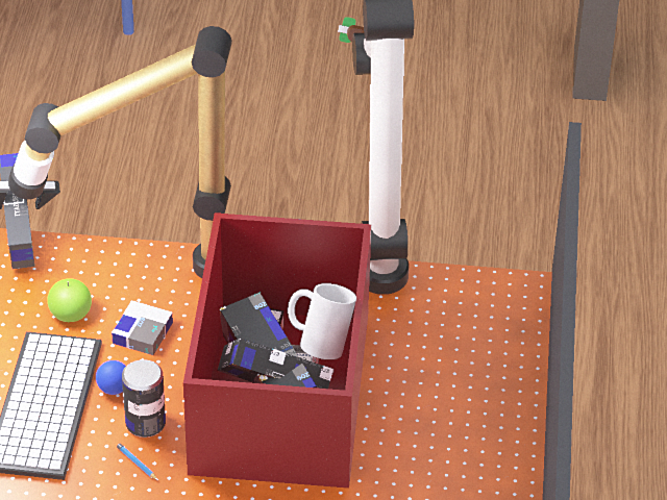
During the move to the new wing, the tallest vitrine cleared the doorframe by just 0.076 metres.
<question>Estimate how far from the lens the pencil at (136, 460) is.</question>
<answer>About 3.65 metres from the camera.</answer>
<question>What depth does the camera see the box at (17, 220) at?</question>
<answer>About 3.89 metres from the camera.</answer>
